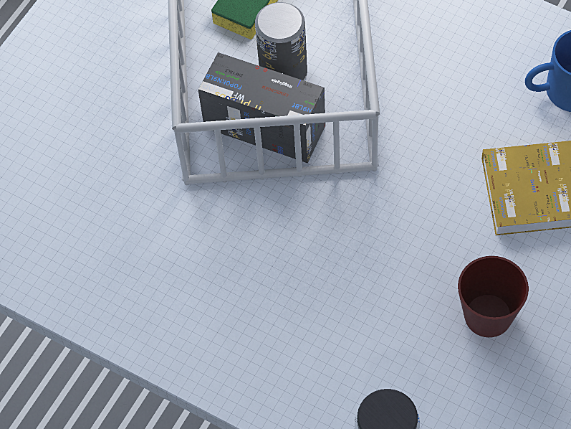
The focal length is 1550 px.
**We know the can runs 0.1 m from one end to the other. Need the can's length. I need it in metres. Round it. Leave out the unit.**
0.1

